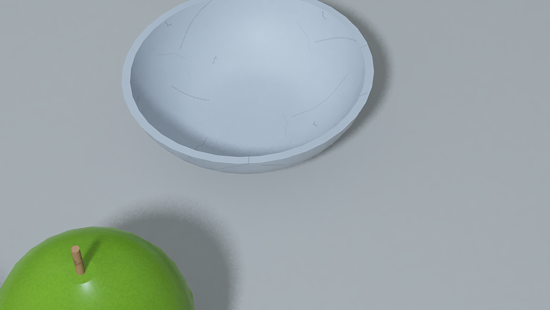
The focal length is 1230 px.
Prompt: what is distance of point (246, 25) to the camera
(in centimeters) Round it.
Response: 47 cm

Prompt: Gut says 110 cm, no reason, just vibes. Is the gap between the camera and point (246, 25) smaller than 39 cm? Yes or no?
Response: no

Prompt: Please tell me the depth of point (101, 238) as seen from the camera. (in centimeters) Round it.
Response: 35 cm

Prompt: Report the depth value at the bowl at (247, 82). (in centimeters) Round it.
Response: 46 cm

